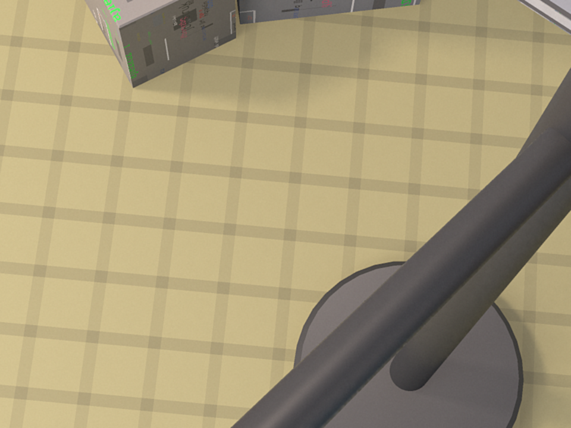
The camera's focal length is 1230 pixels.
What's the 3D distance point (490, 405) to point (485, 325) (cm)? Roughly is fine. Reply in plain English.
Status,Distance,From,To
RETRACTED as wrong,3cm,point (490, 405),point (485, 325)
My estimate is 4cm.

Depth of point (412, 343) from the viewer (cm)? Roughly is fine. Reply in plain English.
The depth is 52cm.

